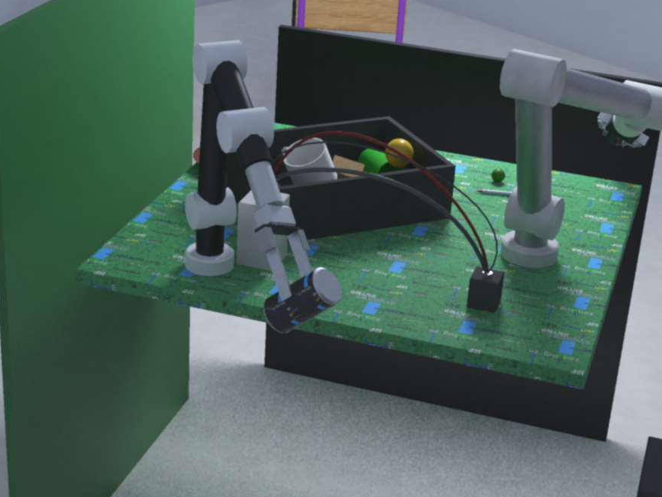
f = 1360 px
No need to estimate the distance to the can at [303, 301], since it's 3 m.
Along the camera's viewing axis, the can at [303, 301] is 3 m out.
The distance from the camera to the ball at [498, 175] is 4.19 m.
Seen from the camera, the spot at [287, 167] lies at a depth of 3.78 m.
